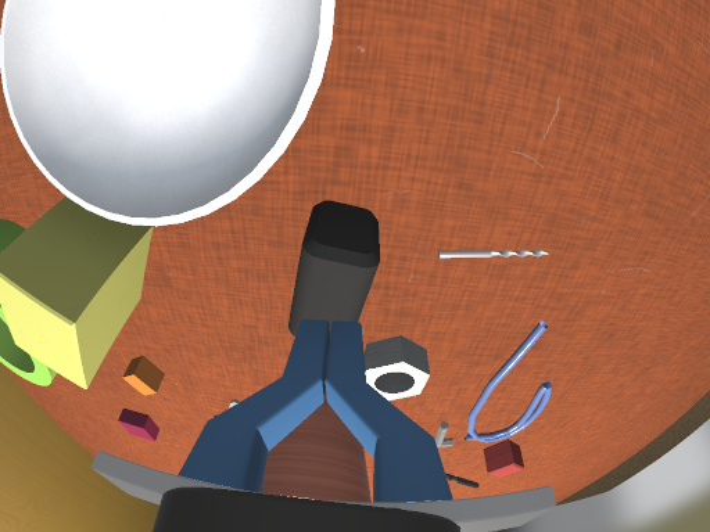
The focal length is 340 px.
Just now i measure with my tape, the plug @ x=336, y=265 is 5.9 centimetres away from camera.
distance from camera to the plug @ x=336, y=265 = 5.9 centimetres
